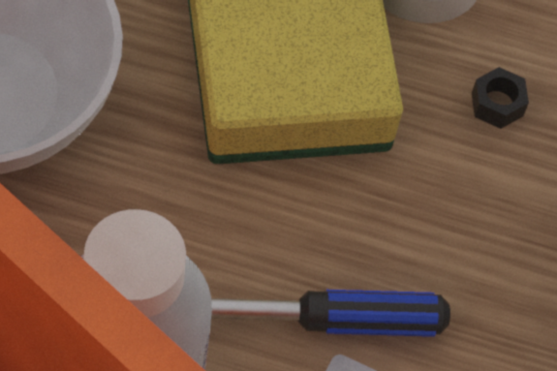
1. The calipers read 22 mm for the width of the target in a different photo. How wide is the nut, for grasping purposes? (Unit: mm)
21
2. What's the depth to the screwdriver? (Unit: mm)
601
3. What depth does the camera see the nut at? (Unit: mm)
658
